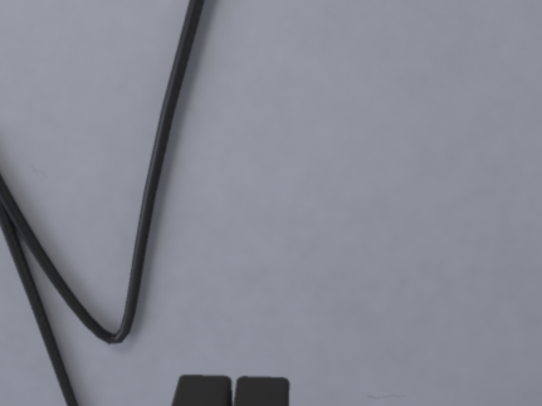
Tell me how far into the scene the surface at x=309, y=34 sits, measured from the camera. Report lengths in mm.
184 mm
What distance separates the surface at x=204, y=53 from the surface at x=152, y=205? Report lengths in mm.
61 mm
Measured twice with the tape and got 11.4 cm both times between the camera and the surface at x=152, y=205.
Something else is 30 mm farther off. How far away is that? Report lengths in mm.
144 mm
